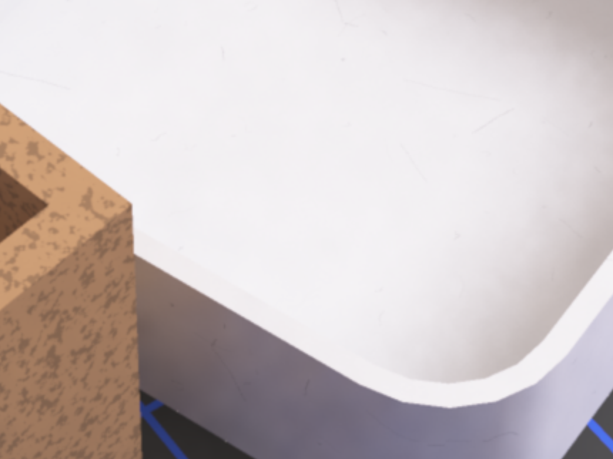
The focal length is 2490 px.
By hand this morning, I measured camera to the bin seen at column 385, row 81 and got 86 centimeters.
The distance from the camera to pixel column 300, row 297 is 80 centimeters.
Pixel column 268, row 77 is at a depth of 86 centimeters.
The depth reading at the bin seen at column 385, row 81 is 86 centimeters.
